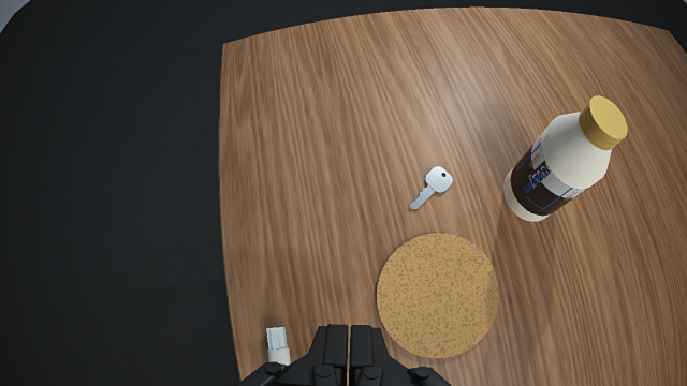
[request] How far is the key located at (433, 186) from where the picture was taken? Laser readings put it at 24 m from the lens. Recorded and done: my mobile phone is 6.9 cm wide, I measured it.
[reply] 24 m can't be right. It looks like about 24.1 cm.
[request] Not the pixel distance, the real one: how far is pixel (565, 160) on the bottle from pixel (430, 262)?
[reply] 11.6 cm
